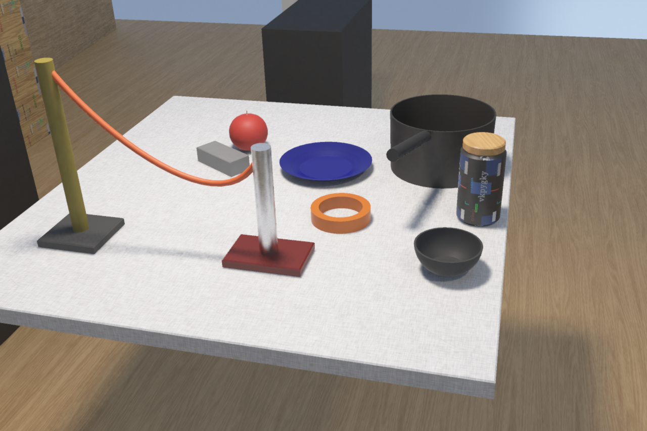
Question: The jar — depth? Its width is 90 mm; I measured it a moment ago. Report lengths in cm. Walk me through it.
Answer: True size: about 9.0 cm (from the question)
Edges: (458, 177), (503, 181)
Size in pixels = sqrt((503 - 458)^2 + (181 - 177)^2) = 45 px
Focal length: about 710 px
Depth = focal length * true size / size in pixels = 710 * 9.0 / 45 = 142.0 cm
